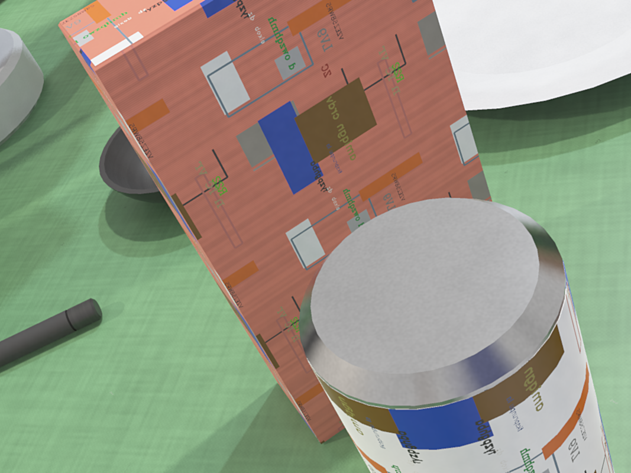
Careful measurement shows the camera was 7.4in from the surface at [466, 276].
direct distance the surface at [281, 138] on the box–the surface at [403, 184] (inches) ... 2.1
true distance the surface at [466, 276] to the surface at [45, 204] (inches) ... 16.5
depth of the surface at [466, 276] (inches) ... 7.4
